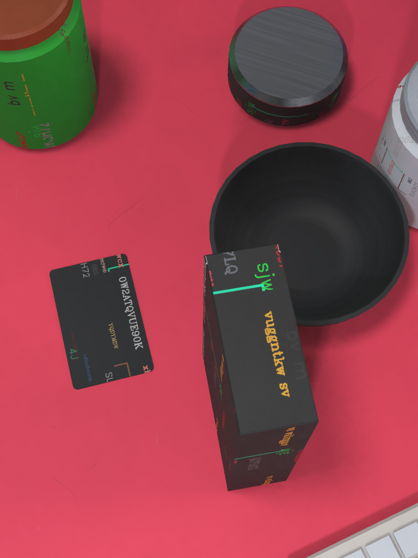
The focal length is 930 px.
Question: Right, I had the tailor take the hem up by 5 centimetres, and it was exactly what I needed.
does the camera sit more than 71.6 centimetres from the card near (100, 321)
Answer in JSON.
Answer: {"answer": false}

